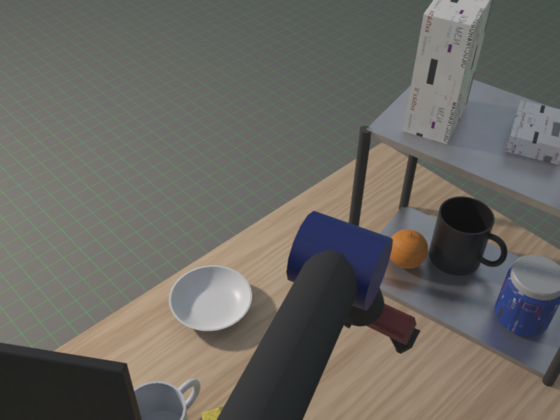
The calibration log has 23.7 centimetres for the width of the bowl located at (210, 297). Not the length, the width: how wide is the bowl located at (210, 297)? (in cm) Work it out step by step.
Real span ≈ 23.7 cm (your figure)
So the width is 23.7 cm.
